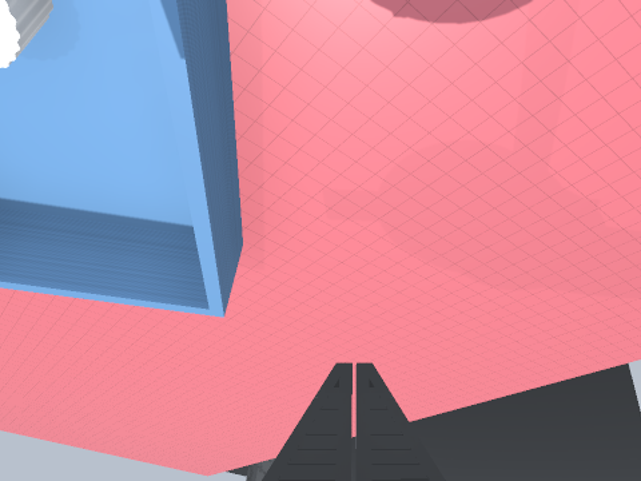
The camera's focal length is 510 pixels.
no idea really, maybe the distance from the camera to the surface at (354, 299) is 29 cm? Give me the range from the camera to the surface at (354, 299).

approx. 32.4 cm

